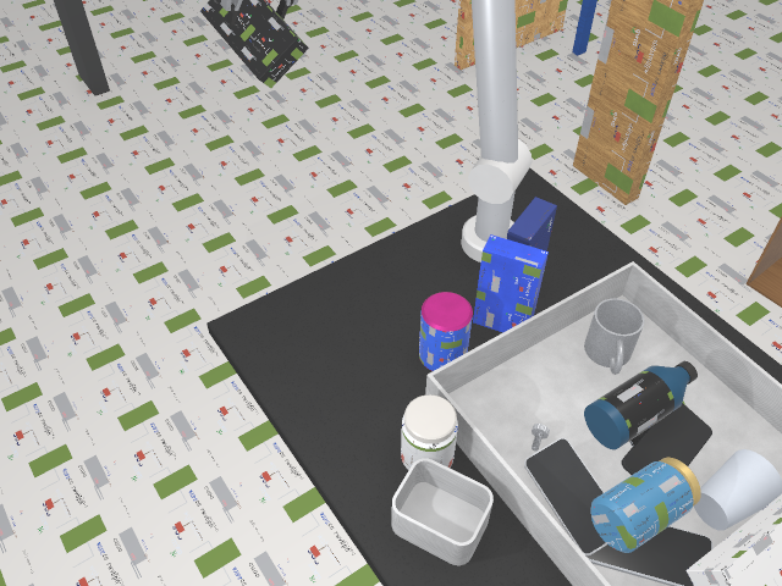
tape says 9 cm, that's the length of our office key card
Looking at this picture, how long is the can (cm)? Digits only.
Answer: 11
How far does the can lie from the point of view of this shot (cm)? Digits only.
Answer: 107
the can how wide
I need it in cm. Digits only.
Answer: 7
